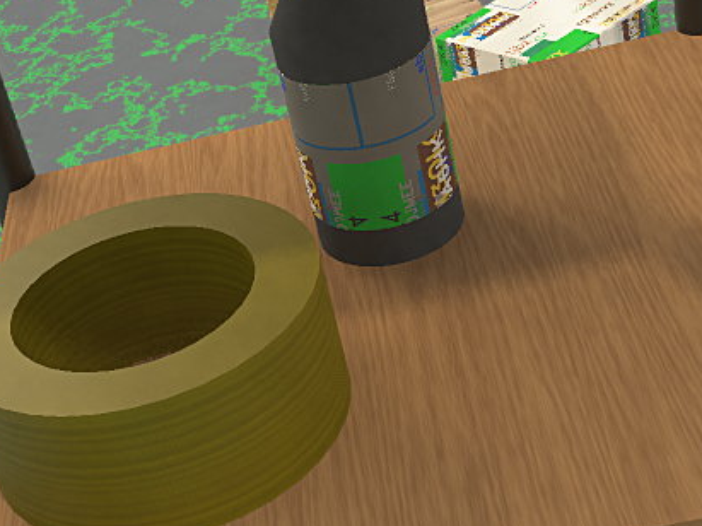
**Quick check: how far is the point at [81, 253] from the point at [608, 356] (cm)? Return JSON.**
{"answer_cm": 16.8}

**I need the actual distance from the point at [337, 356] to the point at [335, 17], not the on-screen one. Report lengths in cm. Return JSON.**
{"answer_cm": 10.9}

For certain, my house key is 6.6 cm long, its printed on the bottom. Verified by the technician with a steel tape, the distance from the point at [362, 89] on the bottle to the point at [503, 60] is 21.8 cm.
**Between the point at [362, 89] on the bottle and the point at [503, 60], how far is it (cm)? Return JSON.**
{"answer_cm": 21.8}

